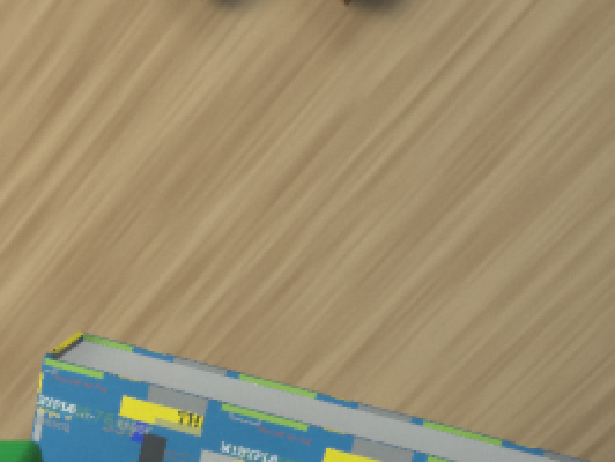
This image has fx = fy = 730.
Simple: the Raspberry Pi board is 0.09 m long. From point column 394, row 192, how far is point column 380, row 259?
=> Roughly 0.02 m
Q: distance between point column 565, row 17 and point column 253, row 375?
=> Roughly 0.136 m
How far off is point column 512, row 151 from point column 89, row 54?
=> Roughly 0.123 m
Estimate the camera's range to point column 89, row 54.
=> Roughly 0.216 m
